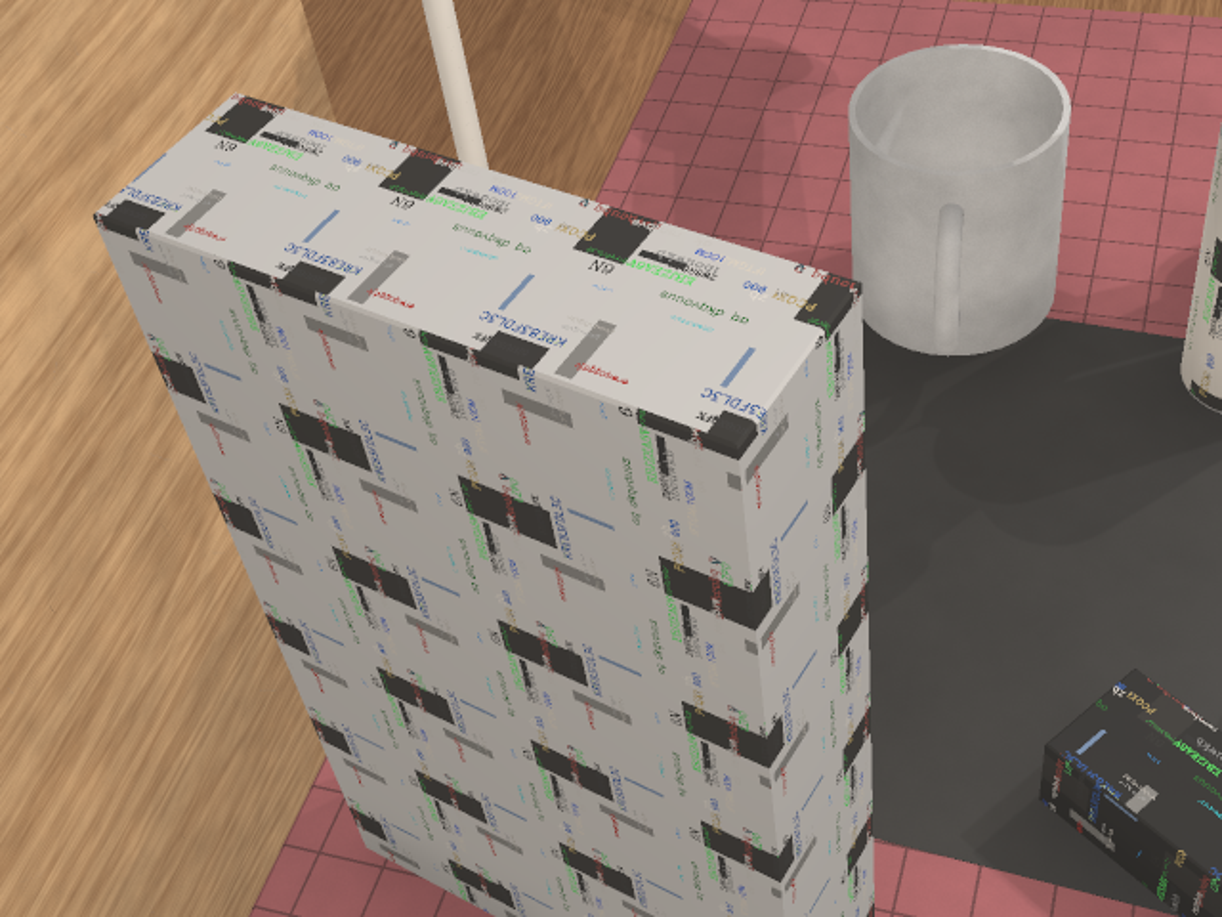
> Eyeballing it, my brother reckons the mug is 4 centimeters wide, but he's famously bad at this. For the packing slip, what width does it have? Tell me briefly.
Somewhere near 9 centimeters.
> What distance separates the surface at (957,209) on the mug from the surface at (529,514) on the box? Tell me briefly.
Close to 36 centimeters.
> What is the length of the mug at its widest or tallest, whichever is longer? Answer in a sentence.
I'd put the mug at 13 centimeters.
